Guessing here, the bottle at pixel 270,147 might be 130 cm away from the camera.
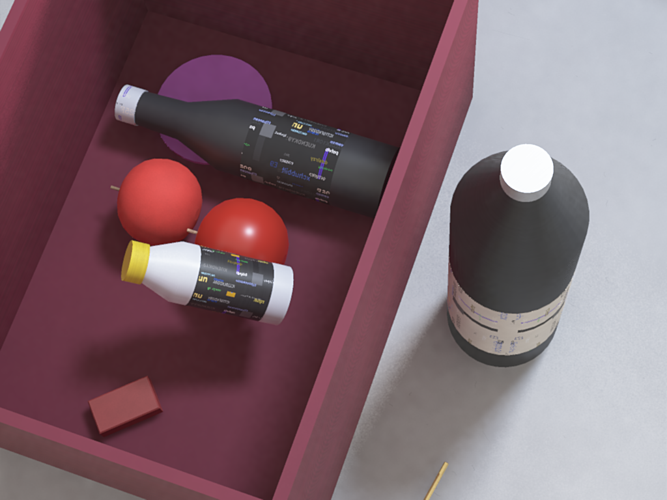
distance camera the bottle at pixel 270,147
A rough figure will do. It's about 109 cm away.
